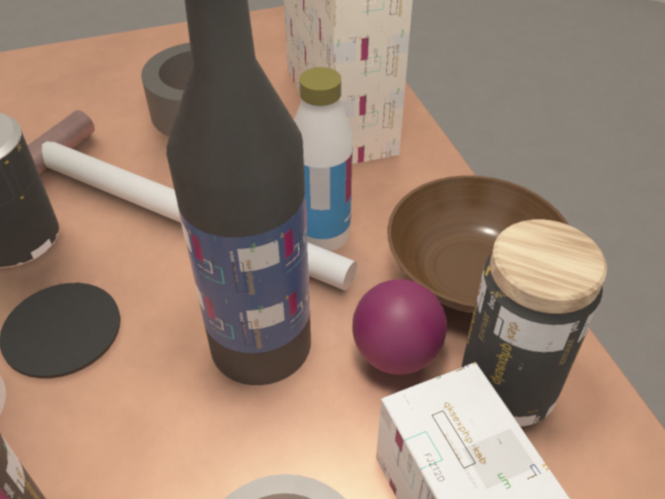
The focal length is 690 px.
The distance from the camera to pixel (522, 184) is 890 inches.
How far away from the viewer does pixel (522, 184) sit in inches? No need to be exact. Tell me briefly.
It looks closer to 69 inches, so I'd double-check that 890 inches.

